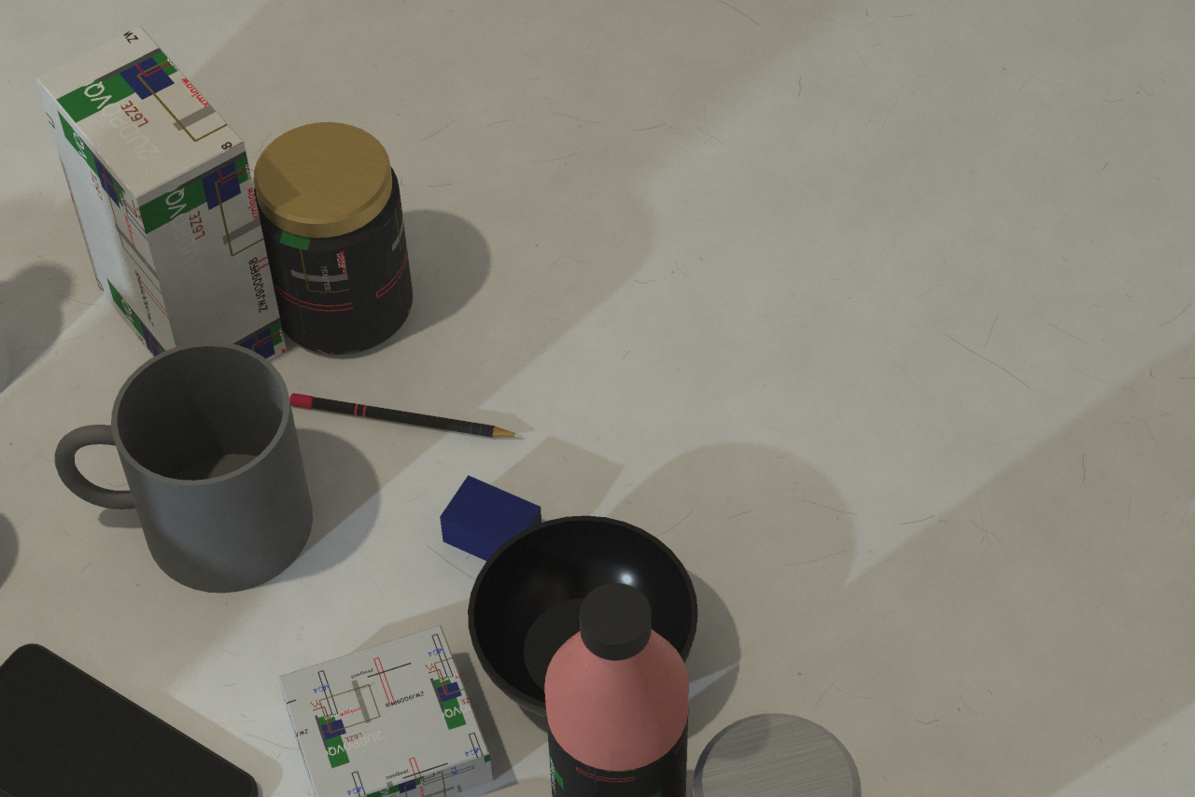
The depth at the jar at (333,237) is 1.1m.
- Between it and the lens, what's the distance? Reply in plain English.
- 1.1m, as you mentioned.
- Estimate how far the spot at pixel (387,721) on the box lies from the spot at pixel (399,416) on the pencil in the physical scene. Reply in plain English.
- Straight line: 0.183m.
